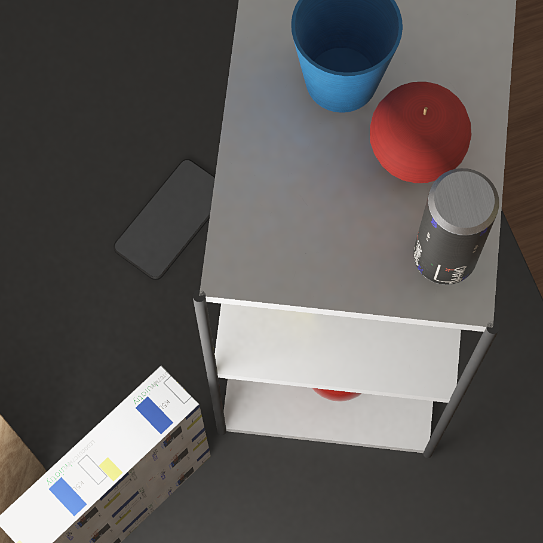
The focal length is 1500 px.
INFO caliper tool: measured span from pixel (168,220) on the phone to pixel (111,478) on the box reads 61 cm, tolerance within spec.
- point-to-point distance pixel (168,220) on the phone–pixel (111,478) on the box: 61 cm
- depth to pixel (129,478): 199.9 cm
